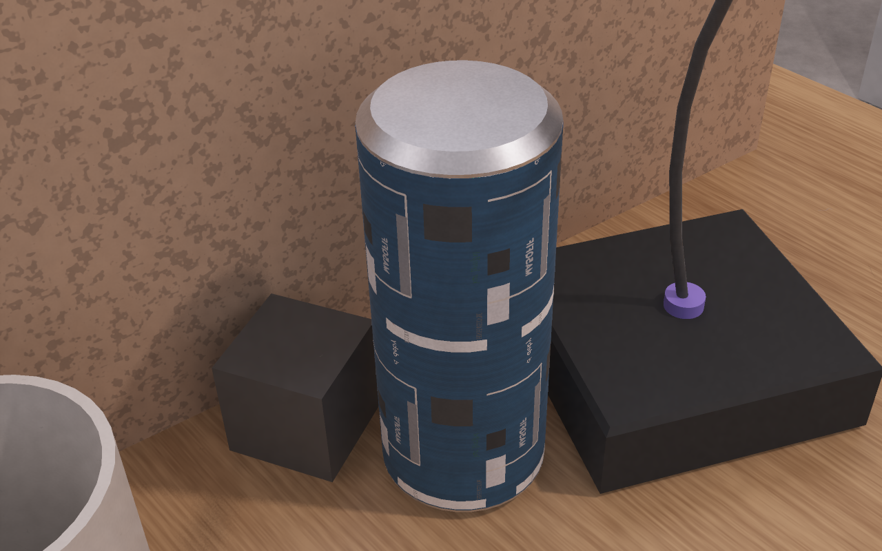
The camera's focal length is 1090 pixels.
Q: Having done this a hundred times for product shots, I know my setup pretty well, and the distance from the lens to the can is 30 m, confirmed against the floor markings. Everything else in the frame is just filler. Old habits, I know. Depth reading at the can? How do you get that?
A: 30 m can't be right, so I'll go by the picture.
Real size ≈ 5.1 cm
Edge pixels: (368, 286), (553, 286)
Size in pixels = 553 - 368 = 185 px
Distance from the camera = focal length × real size / size in pixels = 1090 × 5.1 / 185 = 30.0 cm
